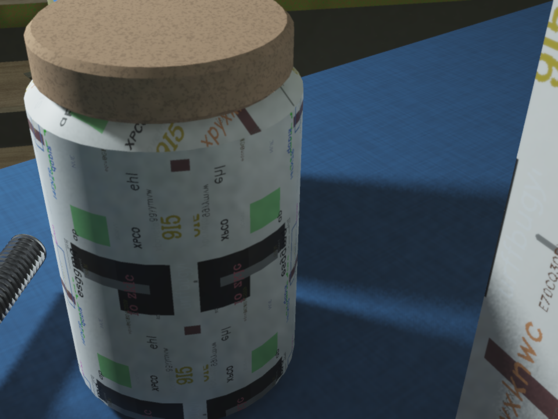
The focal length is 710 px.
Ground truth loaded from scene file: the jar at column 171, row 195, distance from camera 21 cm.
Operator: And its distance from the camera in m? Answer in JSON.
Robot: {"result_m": 0.21}
